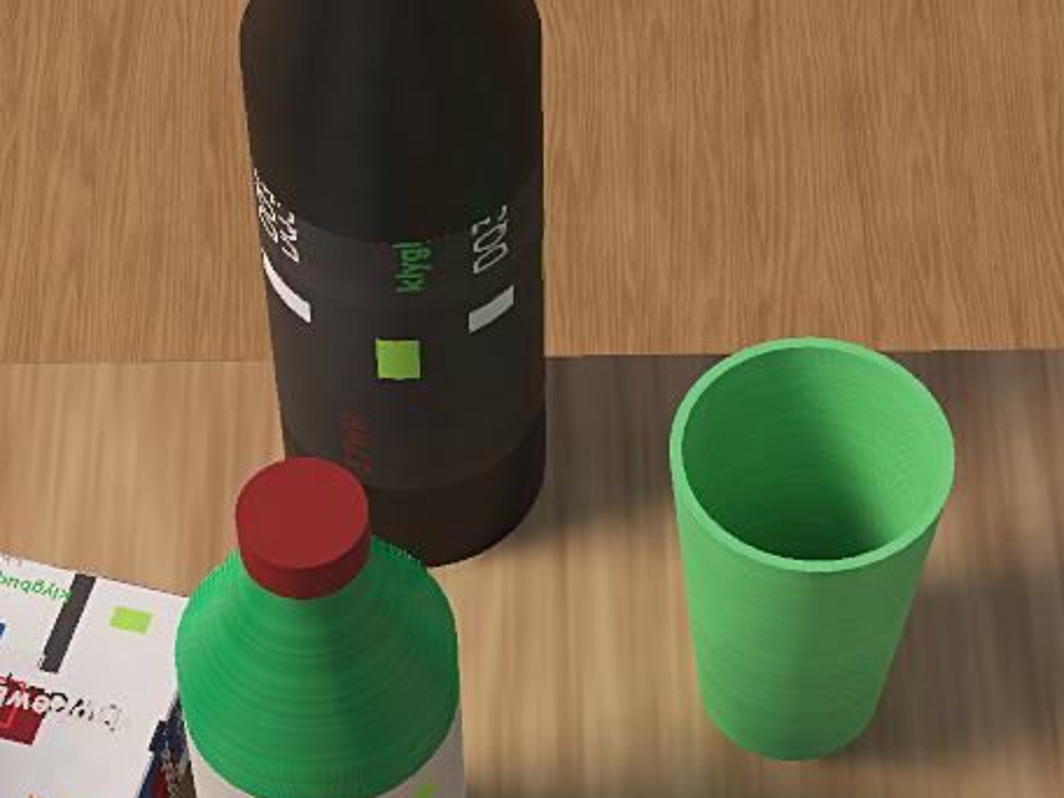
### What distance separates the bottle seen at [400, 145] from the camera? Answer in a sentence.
The range from the camera to the bottle seen at [400, 145] is 84.8 centimeters.

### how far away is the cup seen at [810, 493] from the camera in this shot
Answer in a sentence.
In camera coordinates, the cup seen at [810, 493] has a depth of 94.9 centimeters.

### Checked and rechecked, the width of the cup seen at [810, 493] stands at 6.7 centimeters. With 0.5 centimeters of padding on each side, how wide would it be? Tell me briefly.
It works out to 7.7 centimeters.

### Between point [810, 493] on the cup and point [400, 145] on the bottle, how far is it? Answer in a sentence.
A straight line from point [400, 145] on the bottle to point [810, 493] on the cup would be 17.1 centimeters long.

